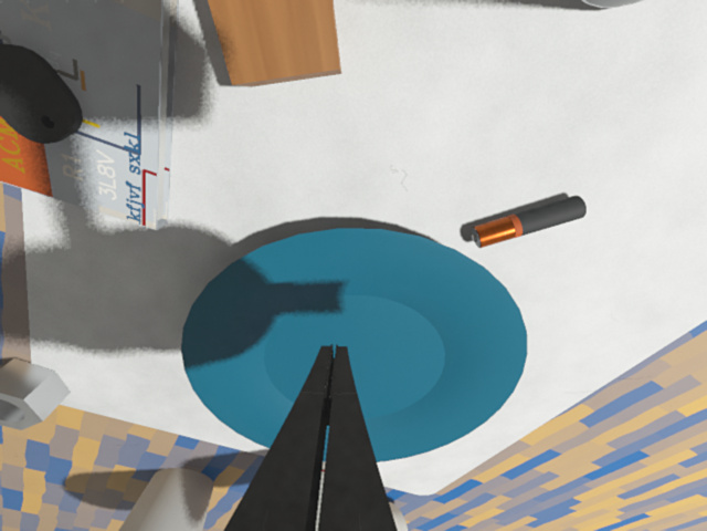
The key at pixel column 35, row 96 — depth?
I'd estimate 9 cm.
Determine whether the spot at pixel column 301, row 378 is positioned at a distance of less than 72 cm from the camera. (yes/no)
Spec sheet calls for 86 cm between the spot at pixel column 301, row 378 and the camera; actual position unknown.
Yes.
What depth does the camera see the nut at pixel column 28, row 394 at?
17 cm from the camera.
